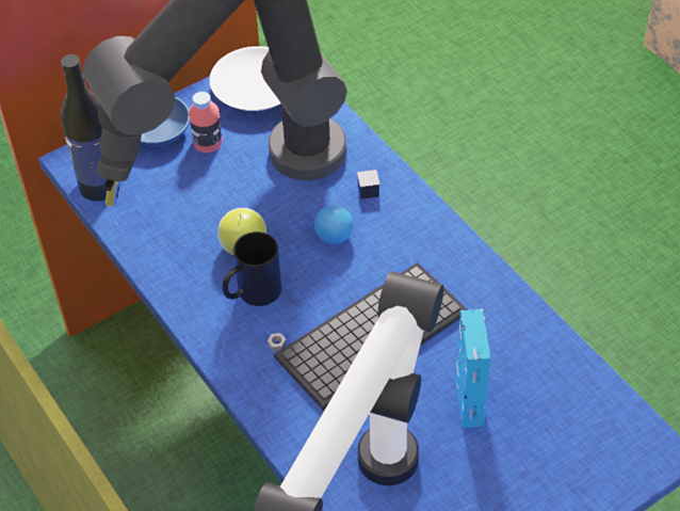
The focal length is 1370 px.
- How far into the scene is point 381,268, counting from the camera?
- Approx. 2.32 m.
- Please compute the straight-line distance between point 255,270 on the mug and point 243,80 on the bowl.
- Approx. 0.55 m.
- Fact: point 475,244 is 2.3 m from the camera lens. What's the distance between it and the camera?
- 2.3 m.
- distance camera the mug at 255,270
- Approx. 2.16 m.
